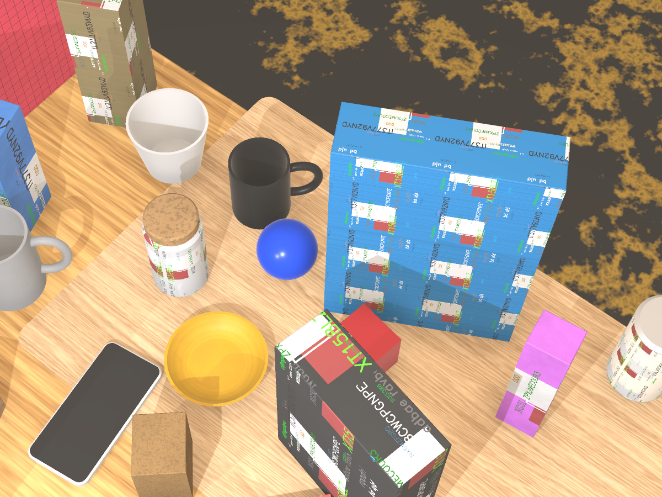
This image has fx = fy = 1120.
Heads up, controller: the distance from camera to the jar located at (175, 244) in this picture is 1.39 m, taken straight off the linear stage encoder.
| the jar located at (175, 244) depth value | 1.39 m |
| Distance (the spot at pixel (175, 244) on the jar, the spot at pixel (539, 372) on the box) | 0.47 m |
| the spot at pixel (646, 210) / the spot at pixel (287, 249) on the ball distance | 1.31 m |
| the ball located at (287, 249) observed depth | 1.46 m |
